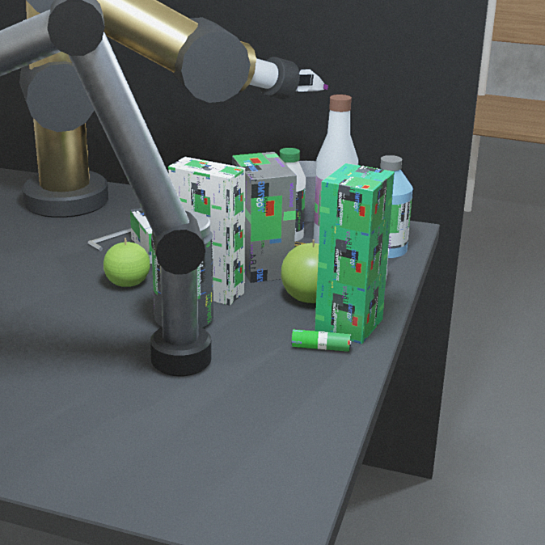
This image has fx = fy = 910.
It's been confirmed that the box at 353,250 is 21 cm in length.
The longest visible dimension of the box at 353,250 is 21 cm.
